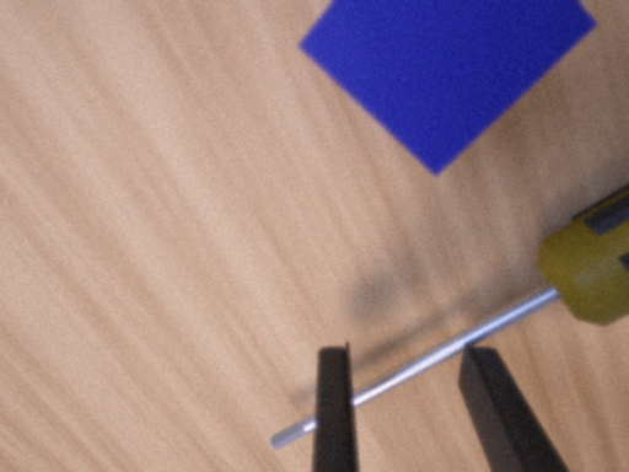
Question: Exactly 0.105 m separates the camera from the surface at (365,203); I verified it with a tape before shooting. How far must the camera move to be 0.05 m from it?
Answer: That comes to 0.055 m.

